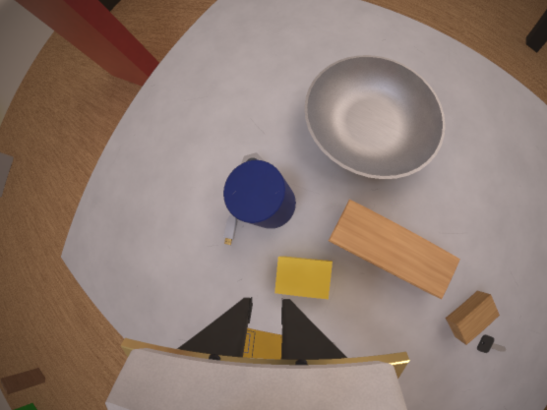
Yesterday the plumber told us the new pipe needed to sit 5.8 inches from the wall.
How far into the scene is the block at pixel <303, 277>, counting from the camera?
9.3 inches
